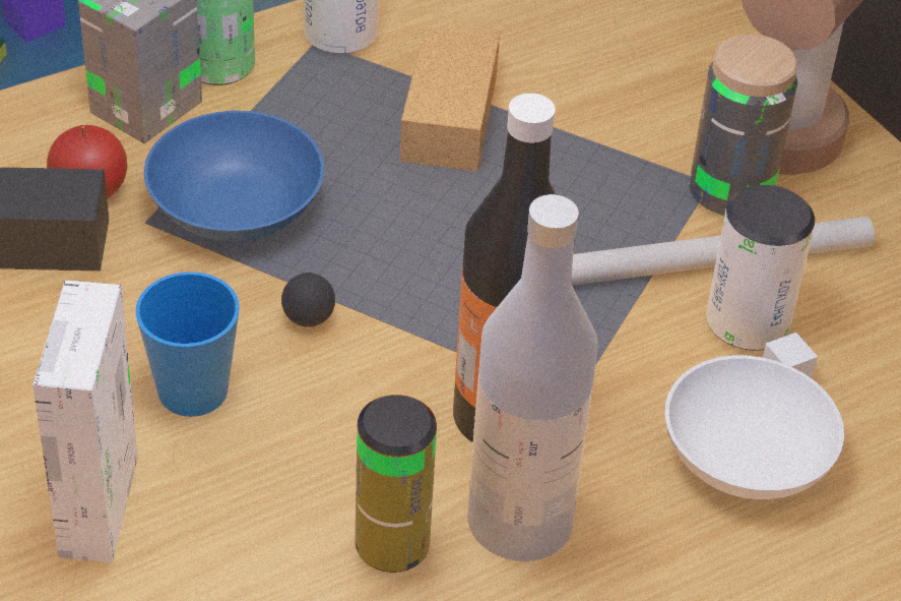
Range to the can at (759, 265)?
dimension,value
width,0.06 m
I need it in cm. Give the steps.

Physical size = 6.0 cm, as given
Endpoints: (717, 259), (801, 276)
Size in the image = sqrt((801 - 717)^2 + (276 - 259)^2) = 86 px
Focal length ≈ 1920 px
Depth = focal length * physical size / size in the image = 1920 * 6.0 / 86 = 134.0 cm
